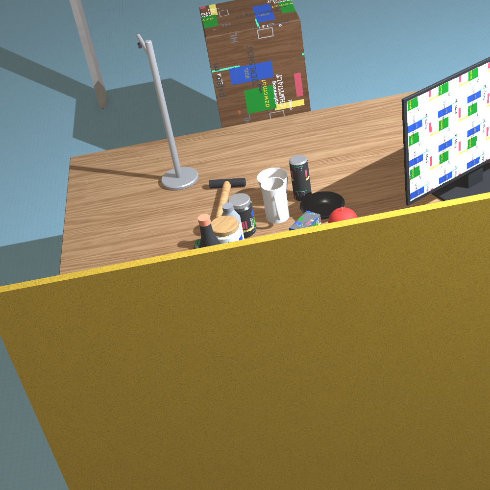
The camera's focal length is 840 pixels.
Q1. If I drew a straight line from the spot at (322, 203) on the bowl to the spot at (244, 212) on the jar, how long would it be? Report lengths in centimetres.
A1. 26 cm

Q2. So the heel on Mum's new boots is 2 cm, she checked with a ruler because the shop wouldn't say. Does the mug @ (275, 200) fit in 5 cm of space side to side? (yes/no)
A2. no

